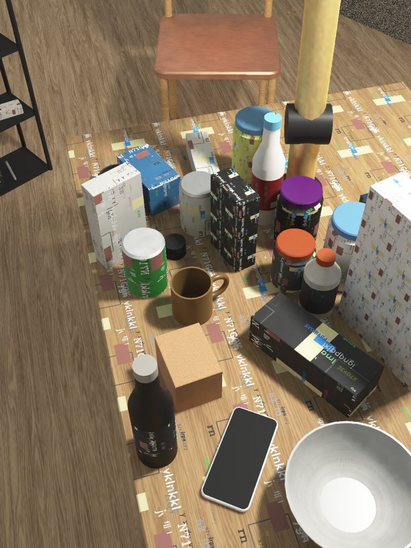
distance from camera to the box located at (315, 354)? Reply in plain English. The depth of the box located at (315, 354) is 940 millimeters.
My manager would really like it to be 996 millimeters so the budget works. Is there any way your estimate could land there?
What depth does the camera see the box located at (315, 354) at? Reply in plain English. Along the camera's viewing axis, the box located at (315, 354) is 940 millimeters out.
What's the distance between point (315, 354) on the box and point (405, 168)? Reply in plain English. Between point (315, 354) on the box and point (405, 168), the distance is 581 millimeters.
